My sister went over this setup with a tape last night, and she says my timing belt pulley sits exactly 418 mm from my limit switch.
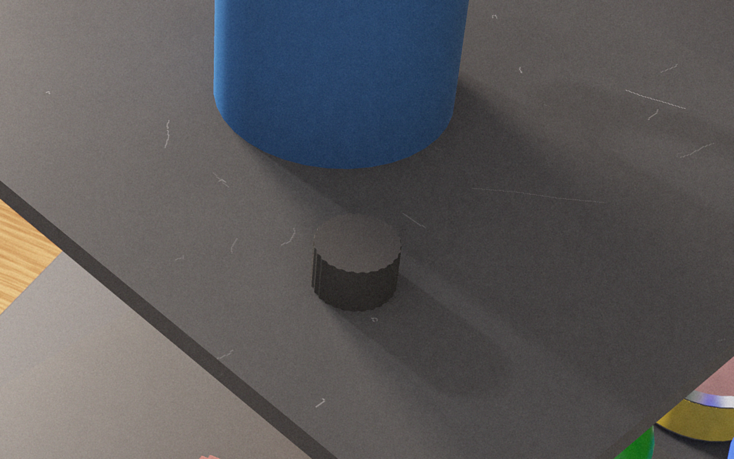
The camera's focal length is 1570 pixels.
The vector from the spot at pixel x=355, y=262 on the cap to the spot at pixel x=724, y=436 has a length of 476 mm.
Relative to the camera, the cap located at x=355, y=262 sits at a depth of 389 mm.
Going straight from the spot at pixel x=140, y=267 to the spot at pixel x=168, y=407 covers 193 mm.
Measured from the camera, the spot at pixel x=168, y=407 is 585 mm away.
